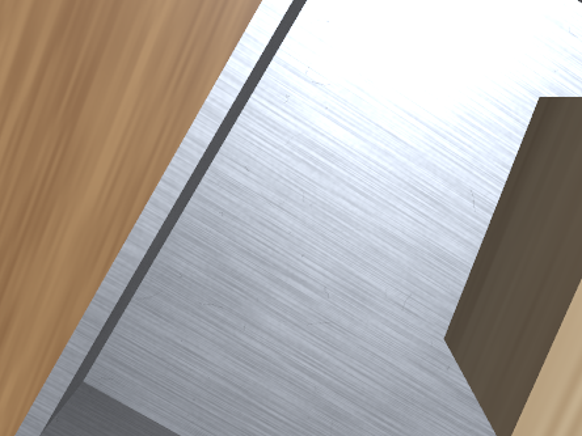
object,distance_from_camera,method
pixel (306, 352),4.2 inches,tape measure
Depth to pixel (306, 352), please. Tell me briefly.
The depth is 4.2 inches.

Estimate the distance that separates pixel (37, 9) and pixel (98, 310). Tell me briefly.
2.2 inches

